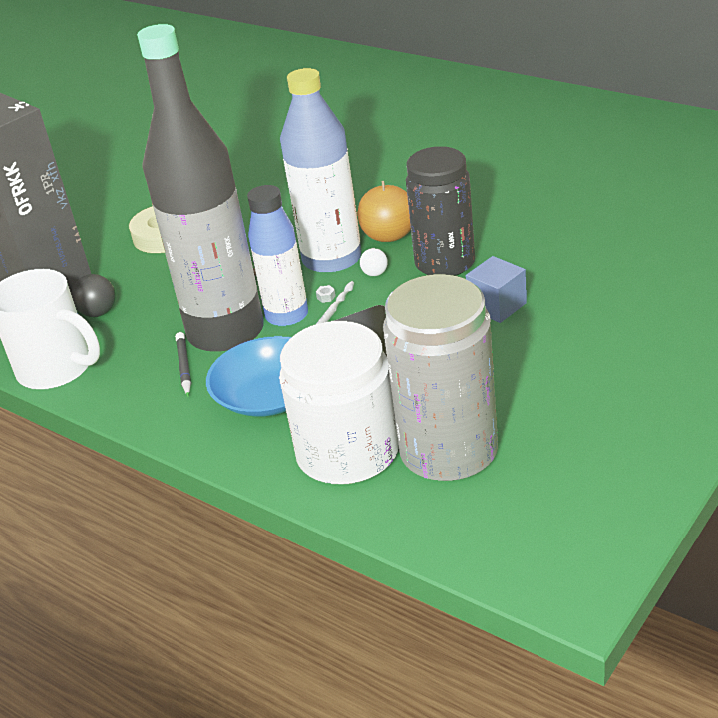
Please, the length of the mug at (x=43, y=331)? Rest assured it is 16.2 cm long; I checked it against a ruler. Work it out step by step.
True size ~ 16.2 cm (as stated)
There's nothing to calculate: the length is 16.2 cm.
